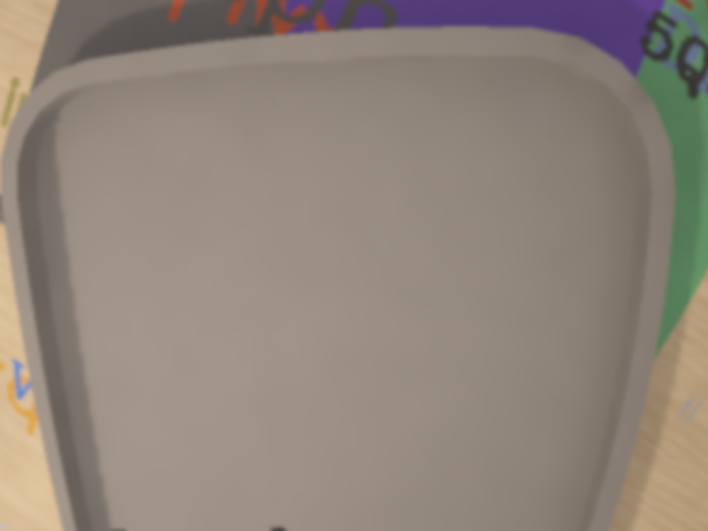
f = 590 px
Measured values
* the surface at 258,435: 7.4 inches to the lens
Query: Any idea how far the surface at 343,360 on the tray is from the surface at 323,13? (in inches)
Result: 3.9
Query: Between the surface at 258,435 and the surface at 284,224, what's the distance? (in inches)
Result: 2.8
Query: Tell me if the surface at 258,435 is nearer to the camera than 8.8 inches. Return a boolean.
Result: True
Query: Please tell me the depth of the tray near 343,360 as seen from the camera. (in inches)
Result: 7
